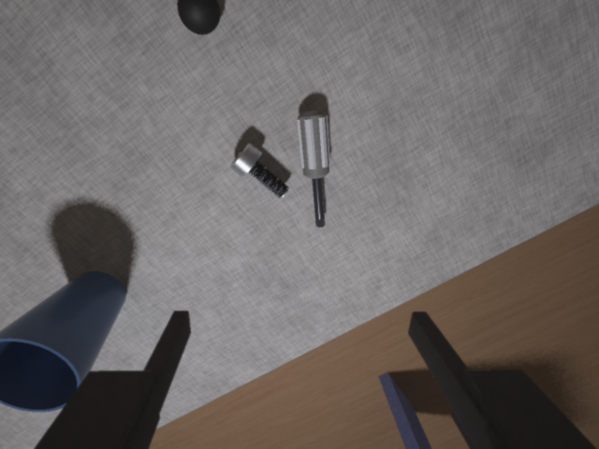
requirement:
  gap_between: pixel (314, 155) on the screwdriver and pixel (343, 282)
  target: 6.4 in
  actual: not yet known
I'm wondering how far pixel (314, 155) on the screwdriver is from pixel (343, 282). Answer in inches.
6.5 in.

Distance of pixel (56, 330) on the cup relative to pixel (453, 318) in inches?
56.6 in.

